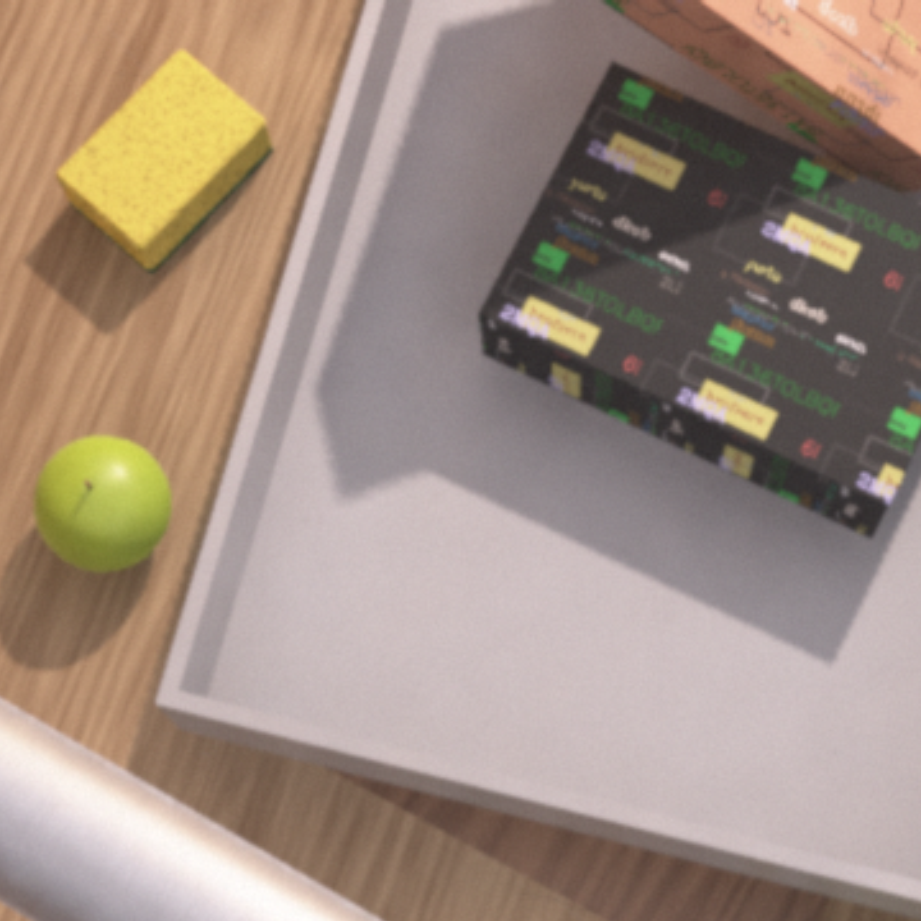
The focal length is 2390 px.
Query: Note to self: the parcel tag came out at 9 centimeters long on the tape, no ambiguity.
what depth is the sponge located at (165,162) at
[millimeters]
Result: 1242
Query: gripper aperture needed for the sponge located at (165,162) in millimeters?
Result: 69
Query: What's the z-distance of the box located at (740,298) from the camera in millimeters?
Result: 1198
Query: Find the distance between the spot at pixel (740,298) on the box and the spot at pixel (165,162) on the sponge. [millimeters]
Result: 309
